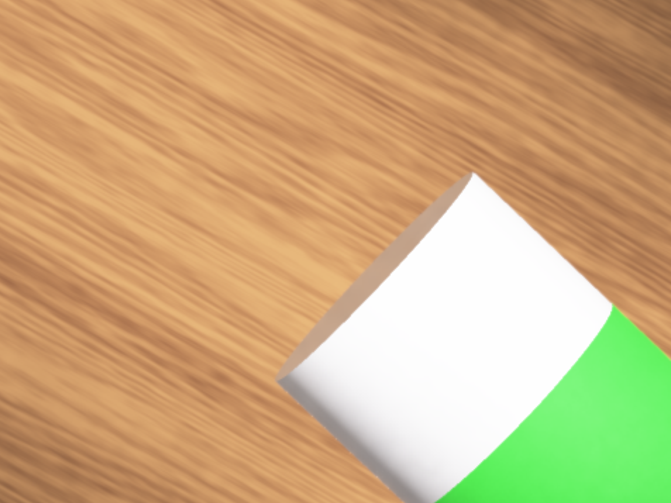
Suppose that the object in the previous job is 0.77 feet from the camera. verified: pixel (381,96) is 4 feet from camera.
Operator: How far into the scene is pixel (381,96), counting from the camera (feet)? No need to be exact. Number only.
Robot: 4
